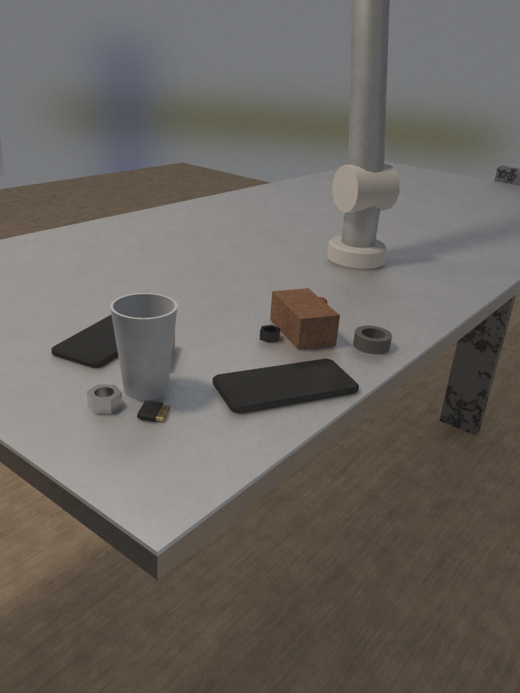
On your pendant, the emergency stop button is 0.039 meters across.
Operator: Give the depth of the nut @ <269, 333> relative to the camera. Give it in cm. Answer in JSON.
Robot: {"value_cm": 82.1}
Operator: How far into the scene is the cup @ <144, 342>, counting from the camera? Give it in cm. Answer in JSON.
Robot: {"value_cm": 64}
